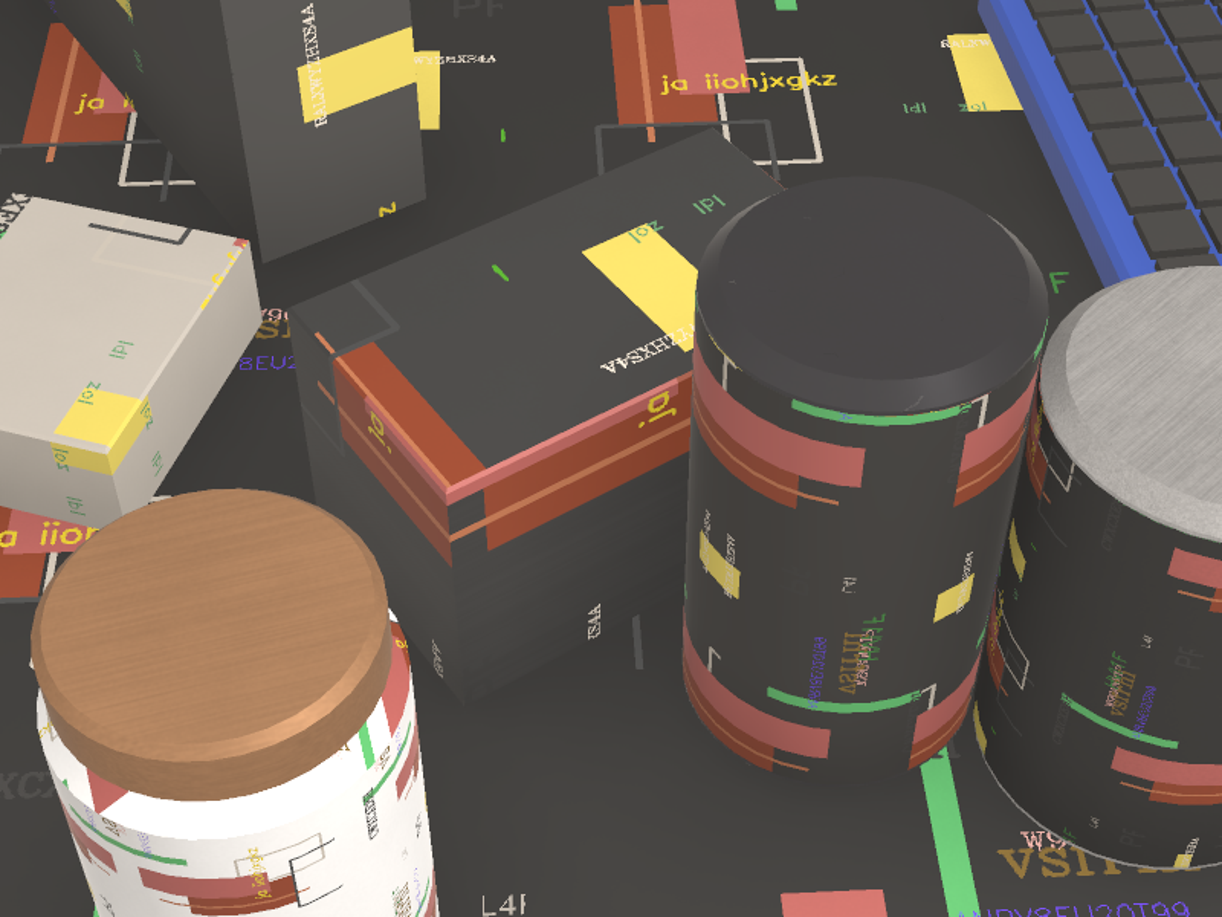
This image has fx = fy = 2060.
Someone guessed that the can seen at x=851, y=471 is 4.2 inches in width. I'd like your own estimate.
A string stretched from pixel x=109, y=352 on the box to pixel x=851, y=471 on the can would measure 8.4 inches.
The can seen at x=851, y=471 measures 2.5 inches across.
